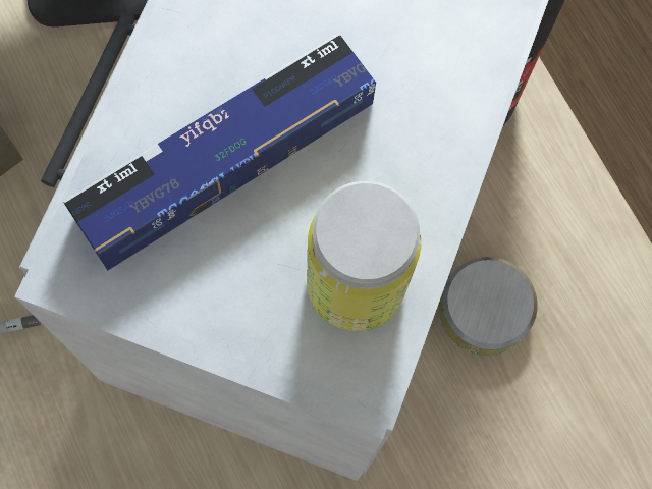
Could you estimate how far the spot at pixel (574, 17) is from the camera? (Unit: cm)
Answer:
175.2
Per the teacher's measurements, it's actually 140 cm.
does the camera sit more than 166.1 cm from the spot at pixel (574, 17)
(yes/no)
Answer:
no
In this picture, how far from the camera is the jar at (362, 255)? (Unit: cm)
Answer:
47
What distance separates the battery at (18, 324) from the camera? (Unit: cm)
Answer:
79.7
